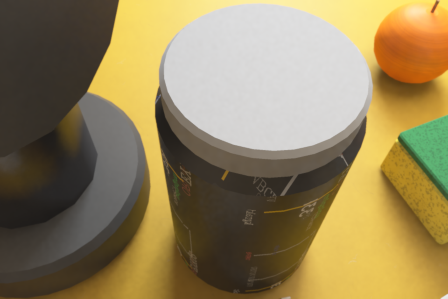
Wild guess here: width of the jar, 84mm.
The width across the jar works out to 73mm.
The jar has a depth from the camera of 134mm.
